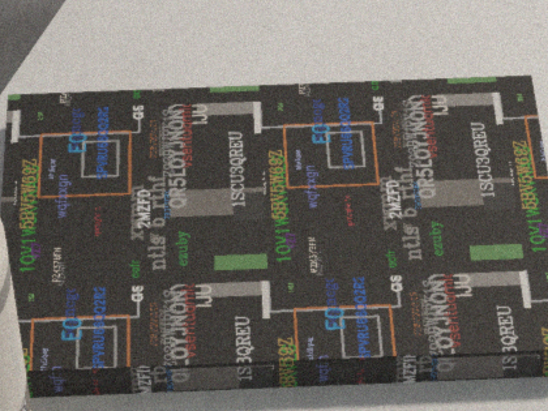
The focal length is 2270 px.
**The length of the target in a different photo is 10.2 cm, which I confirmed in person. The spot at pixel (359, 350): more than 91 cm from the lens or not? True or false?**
False.

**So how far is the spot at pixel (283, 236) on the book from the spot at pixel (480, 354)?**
Roughly 8.4 cm.

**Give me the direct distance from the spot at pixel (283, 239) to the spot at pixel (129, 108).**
Roughly 8.7 cm.

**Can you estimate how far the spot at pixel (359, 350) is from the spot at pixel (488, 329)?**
Roughly 4.4 cm.

